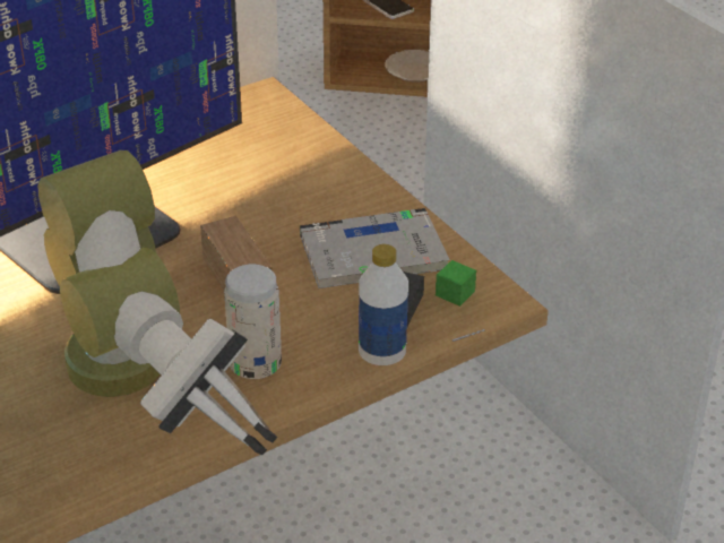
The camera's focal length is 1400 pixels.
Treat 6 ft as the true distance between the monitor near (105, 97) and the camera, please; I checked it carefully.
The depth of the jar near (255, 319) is 5 ft.
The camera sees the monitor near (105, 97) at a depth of 6 ft.
